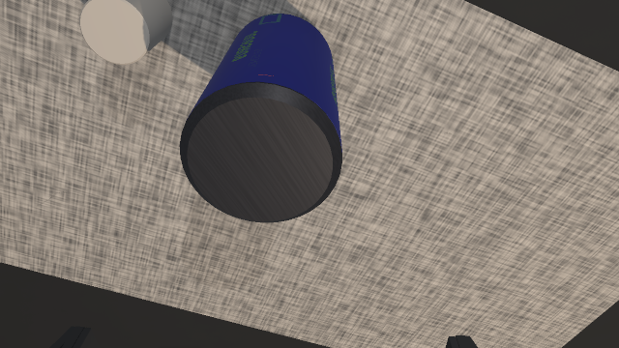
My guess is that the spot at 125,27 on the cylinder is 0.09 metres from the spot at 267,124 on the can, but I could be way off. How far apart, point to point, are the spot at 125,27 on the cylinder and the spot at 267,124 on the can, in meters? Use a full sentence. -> Measured point to point, the spot at 125,27 on the cylinder and the spot at 267,124 on the can are 0.11 metres apart.
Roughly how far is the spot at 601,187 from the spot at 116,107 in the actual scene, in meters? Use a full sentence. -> Taking depth into account, the spot at 601,187 and the spot at 116,107 are 0.36 metres apart.
